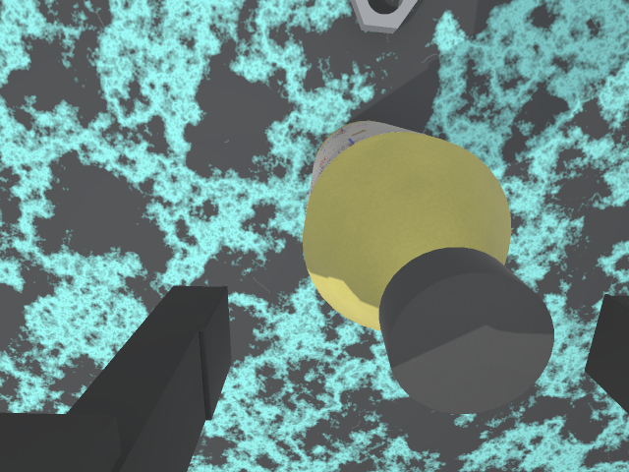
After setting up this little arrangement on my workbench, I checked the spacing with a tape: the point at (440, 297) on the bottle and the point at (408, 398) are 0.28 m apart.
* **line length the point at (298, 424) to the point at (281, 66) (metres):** 0.275
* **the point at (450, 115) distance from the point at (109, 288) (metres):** 0.268
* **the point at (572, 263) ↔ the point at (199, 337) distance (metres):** 0.286
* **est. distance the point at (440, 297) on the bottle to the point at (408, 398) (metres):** 0.28
